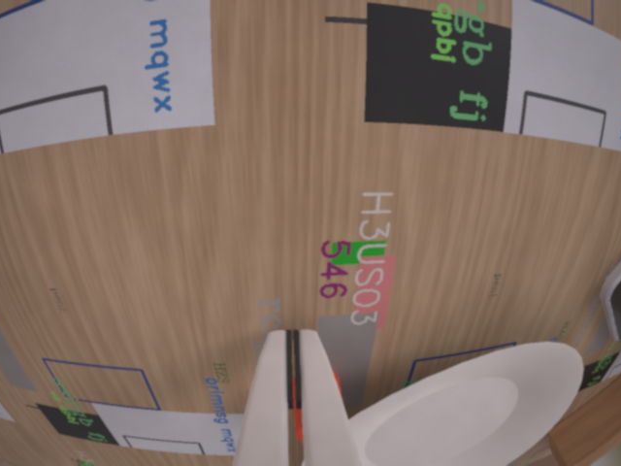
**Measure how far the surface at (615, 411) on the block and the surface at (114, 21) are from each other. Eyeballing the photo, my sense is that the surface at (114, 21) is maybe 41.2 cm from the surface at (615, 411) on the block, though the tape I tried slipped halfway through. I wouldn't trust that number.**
~36.1 cm.

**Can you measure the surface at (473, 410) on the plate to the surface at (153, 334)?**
~15.9 cm.

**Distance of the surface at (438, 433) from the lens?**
~15.9 cm.

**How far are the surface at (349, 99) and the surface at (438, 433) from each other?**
~17.3 cm.

